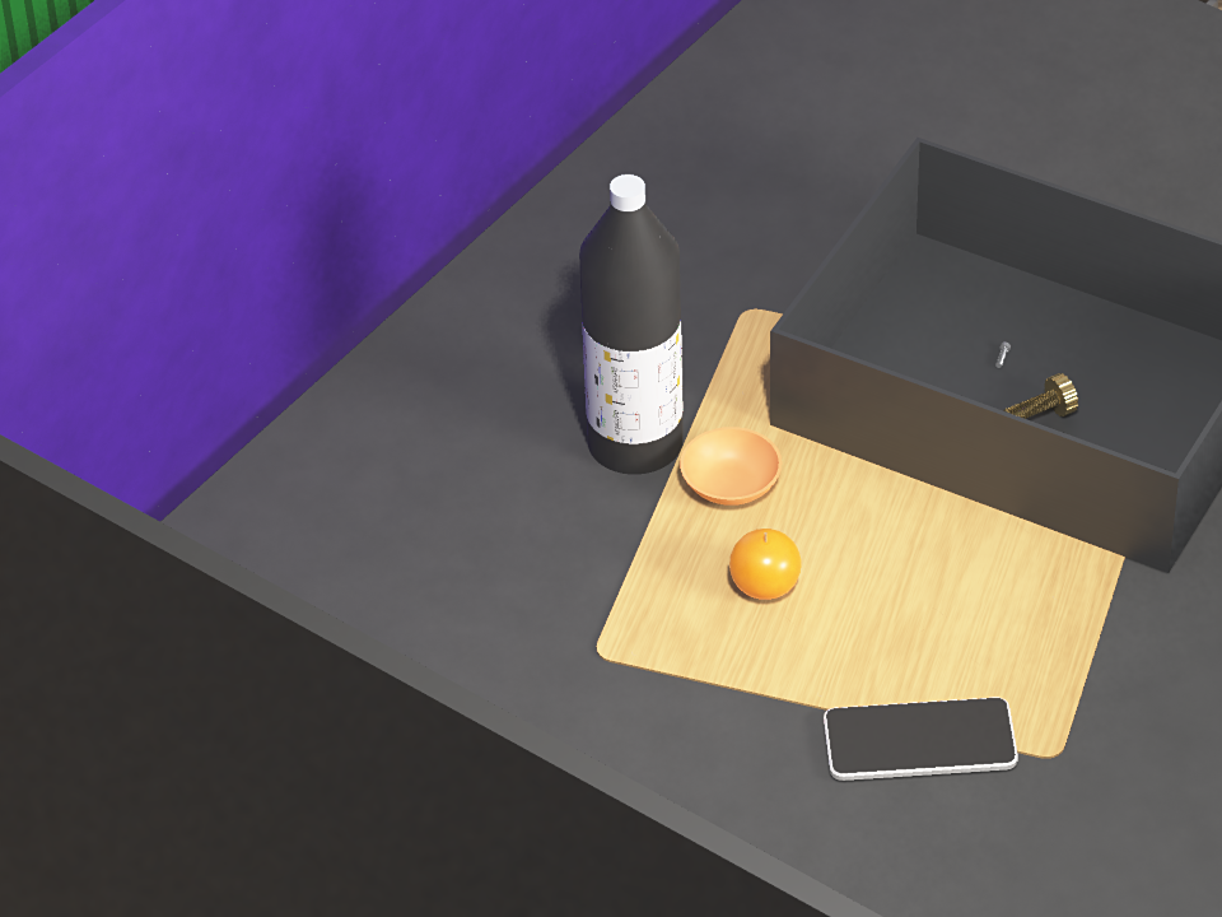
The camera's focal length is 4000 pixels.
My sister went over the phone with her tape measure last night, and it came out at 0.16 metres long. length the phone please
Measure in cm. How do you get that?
Physical size = 16.0 cm (from the question)
There's nothing to calculate: the length is 16.0 cm.
